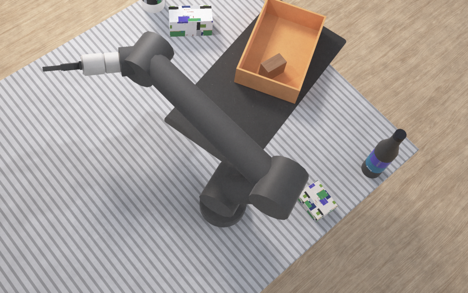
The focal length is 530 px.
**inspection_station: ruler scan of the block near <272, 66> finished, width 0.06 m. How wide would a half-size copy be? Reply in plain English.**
Going by the figure you gave, it's 0.03 m.

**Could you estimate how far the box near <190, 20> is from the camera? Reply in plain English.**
The depth is 1.68 m.

